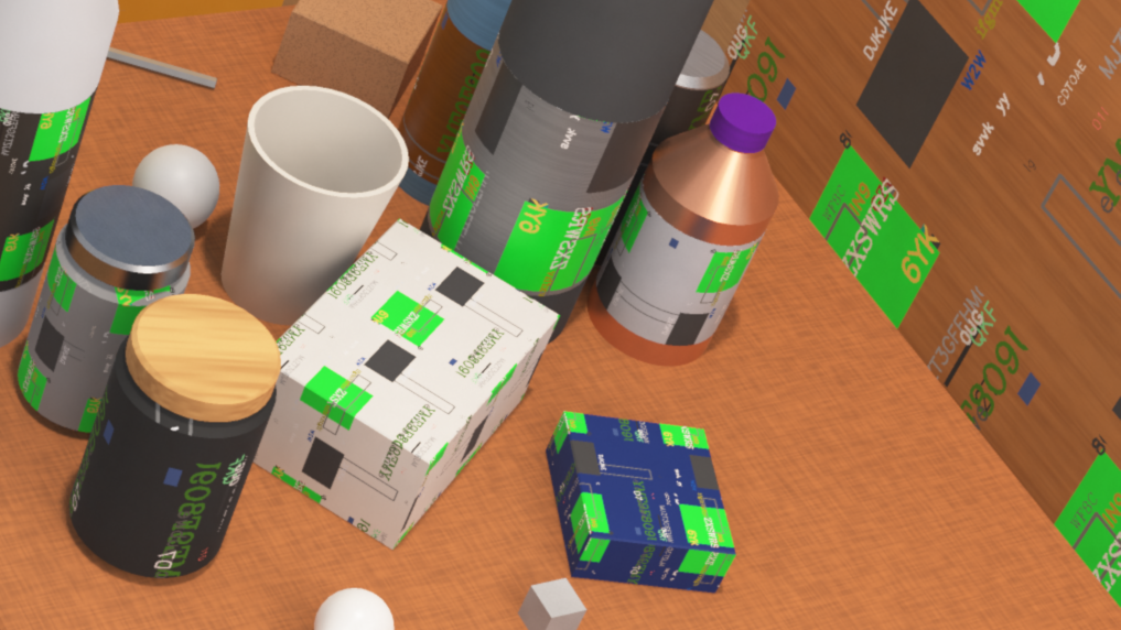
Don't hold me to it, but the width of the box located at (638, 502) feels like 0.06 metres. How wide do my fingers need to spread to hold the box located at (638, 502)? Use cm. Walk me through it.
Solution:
Distance from the camera ~ 145.9 cm
Opposite edges: (554, 492), (724, 511)
Apparent size = sqrt((724 - 554)**2 + (511 - 492)**2) = 171 px
Focal length ~ 3060 px
Physical size = distance from the camera * apparent size / focal length = 145.9 * 171 / 3060 = 8.2 cm
